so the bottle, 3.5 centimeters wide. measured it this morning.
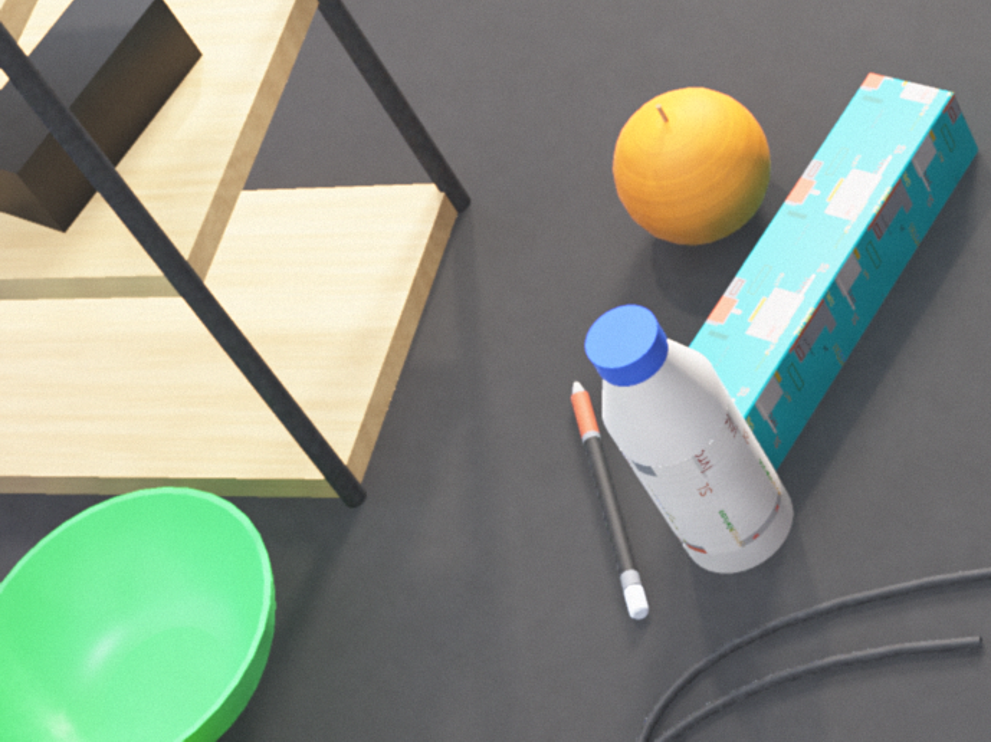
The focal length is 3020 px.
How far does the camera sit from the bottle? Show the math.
Physical span = 3.5 cm, as given
Edge pixels: (634, 469), (734, 405)
Span in pixels = sqrt((734 - 634)**2 + (469 - 405)**2) = 119 px
Depth = focal length * physical span / span in pixels = 3020 * 3.5 / 119 = 88.8 cm
